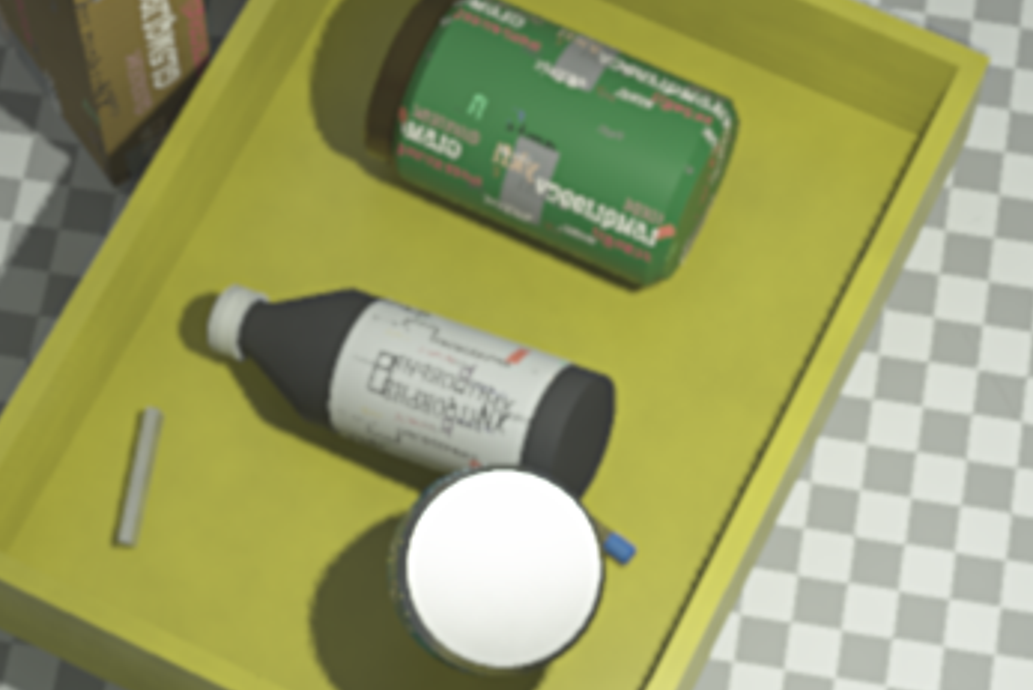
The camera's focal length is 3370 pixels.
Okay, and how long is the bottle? 18 centimetres.
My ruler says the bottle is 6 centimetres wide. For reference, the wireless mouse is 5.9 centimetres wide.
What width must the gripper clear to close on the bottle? 6 centimetres.
